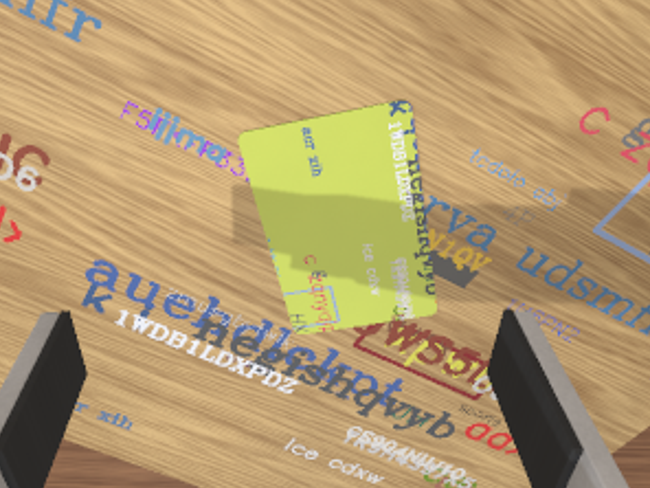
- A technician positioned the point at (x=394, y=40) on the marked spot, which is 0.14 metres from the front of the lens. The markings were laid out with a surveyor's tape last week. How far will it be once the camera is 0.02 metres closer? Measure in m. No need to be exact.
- 0.12 metres
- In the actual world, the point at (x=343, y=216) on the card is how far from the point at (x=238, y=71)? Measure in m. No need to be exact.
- approximately 0.06 metres
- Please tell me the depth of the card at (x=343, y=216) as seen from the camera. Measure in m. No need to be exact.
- approximately 0.17 metres
